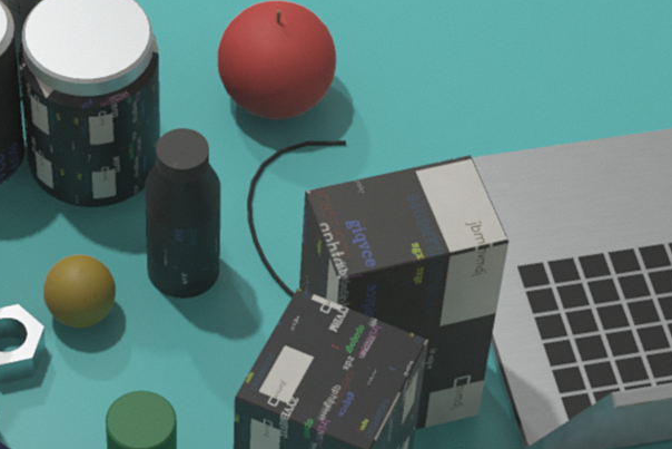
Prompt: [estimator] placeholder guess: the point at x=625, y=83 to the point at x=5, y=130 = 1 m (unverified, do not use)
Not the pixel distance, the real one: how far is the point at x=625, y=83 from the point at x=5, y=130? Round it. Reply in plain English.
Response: A straight line from the point at x=625, y=83 to the point at x=5, y=130 would be 0.4 m long.

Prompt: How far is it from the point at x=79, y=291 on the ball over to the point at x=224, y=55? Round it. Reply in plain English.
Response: Going straight from the point at x=79, y=291 on the ball to the point at x=224, y=55 covers 0.2 m.

